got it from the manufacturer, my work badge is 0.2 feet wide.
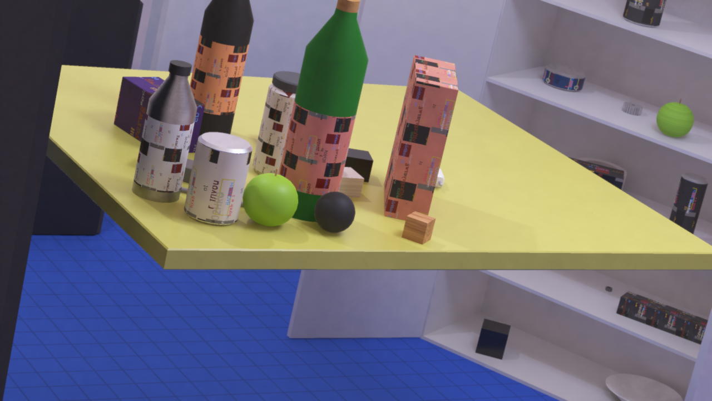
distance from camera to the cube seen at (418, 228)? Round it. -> 9 feet
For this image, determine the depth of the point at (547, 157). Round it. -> 11 feet
